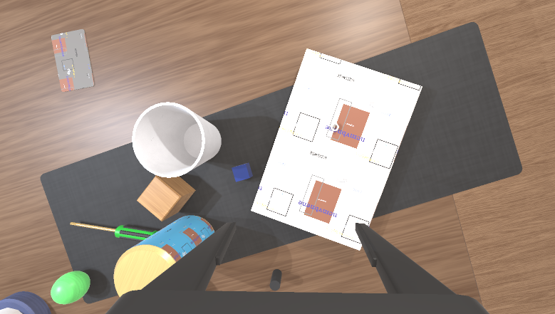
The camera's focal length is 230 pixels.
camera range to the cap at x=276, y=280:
32.3 cm.
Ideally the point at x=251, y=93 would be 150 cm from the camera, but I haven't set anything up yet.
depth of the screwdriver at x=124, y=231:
35.2 cm.
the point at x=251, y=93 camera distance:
34 cm.
